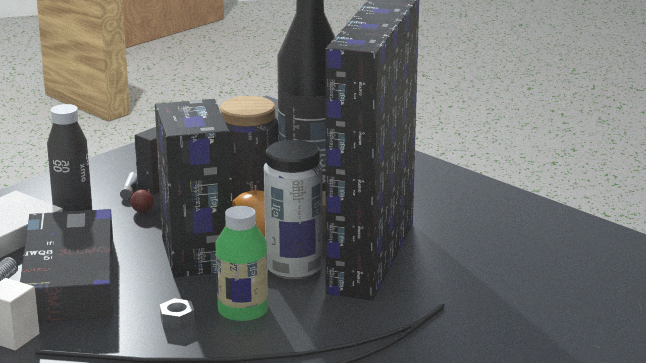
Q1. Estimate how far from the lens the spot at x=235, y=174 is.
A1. about 161 centimeters

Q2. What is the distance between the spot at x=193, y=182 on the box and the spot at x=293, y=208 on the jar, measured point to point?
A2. about 11 centimeters

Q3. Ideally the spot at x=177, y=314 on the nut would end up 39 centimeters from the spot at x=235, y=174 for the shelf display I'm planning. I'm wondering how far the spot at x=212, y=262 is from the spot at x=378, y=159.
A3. about 23 centimeters

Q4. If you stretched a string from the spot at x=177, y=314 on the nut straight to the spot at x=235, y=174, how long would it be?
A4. about 28 centimeters

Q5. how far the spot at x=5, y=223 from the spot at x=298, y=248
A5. about 34 centimeters

